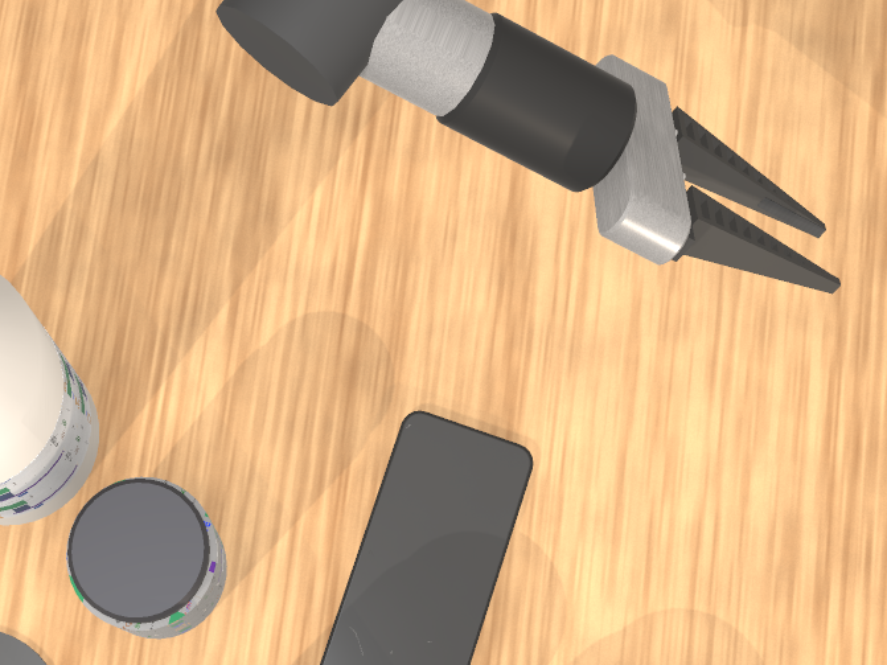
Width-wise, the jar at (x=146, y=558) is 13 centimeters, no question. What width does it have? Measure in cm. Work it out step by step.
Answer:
Physical size ≈ 13.0 cm (your figure)
So the width is 13.0 cm.
